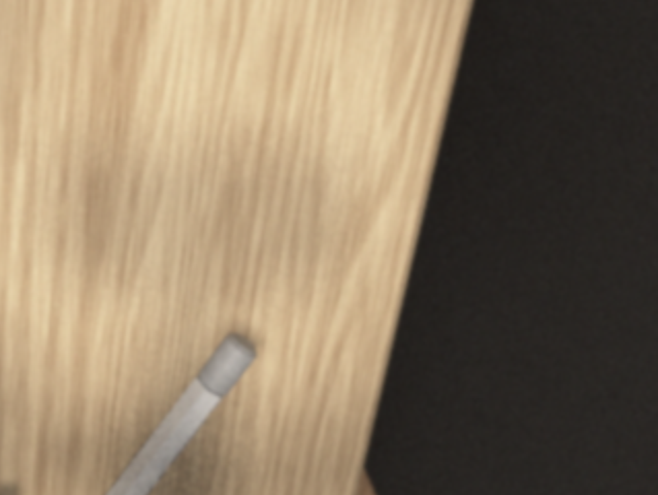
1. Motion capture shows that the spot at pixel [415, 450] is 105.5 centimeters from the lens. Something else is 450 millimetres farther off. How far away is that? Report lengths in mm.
That comes to 1505 millimetres.
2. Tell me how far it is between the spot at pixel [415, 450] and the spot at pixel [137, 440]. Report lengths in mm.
919 millimetres
